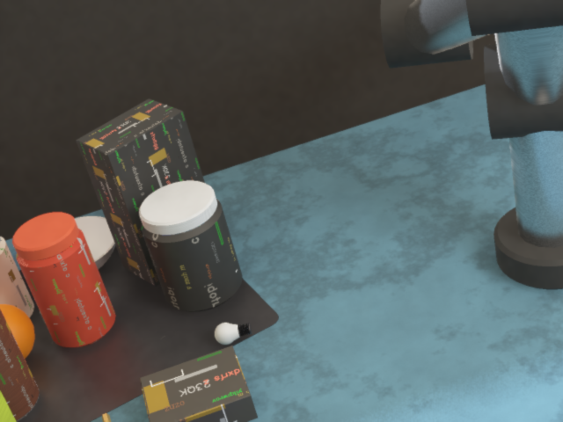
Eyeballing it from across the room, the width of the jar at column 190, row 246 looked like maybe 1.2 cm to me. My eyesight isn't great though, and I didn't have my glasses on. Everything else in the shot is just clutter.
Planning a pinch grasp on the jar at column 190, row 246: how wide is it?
approx. 8.2 cm
